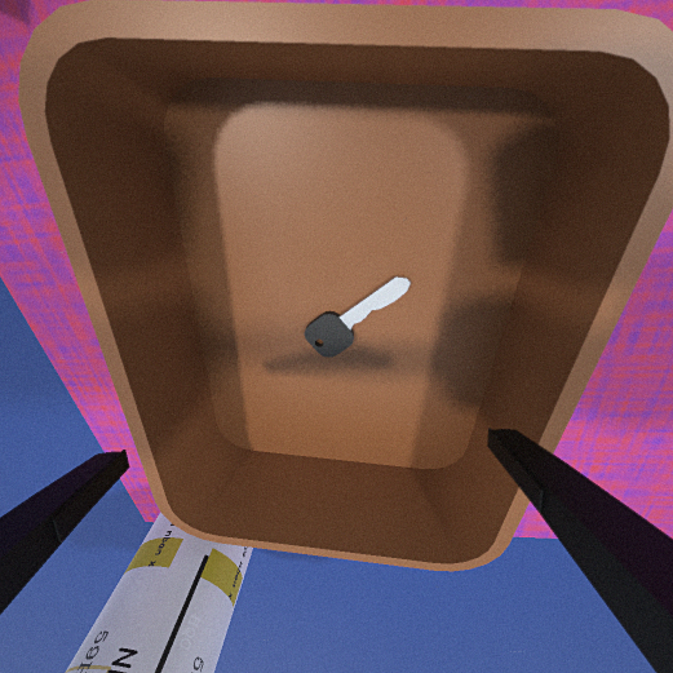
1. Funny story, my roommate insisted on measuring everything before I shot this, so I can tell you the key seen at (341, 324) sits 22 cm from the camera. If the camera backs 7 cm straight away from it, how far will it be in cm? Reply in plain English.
That comes to 29 cm.
